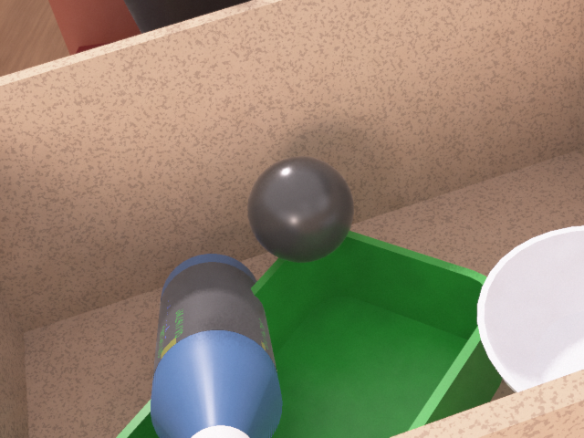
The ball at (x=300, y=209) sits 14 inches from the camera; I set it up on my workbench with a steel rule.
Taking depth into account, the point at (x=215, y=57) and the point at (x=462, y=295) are 6 inches apart.
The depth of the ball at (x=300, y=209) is 14 inches.
